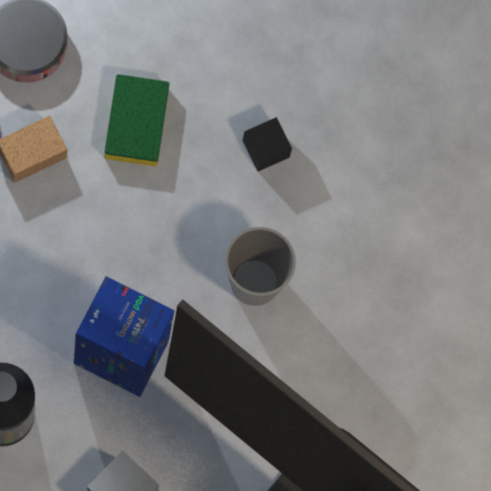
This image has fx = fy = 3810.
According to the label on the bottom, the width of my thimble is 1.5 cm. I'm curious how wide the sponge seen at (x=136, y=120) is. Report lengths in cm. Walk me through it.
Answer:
Depth ≈ 393.1 cm
Edges: (109, 116), (163, 124)
Size in pixels = √((163 - 109)² + (124 - 116)²) = 55 px
True size = depth × size in pixels / focal length = 393.1 × 55 / 3810 = 5.7 cm
